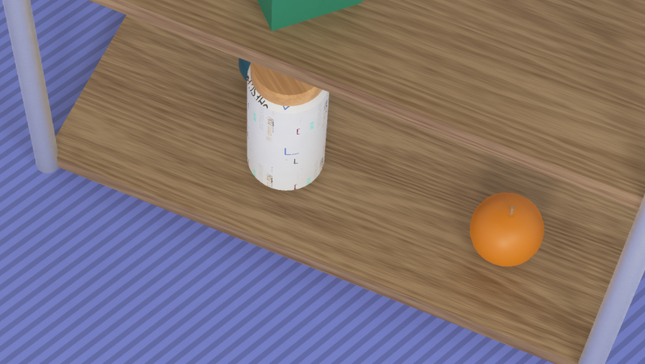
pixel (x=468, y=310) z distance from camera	4.9 ft
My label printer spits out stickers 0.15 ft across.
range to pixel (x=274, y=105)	4.7 ft
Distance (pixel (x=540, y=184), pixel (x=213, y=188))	0.9 ft
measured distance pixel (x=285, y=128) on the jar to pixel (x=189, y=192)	0.4 ft
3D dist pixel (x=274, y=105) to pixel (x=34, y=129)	0.7 ft
